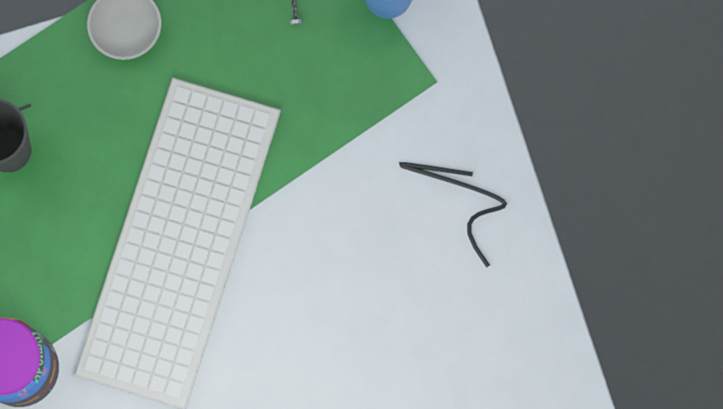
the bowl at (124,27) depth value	7.5 ft.
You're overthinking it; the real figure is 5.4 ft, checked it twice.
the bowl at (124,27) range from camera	5.4 ft.
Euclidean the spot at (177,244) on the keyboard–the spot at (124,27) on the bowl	0.6 ft.
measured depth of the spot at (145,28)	5.4 ft.
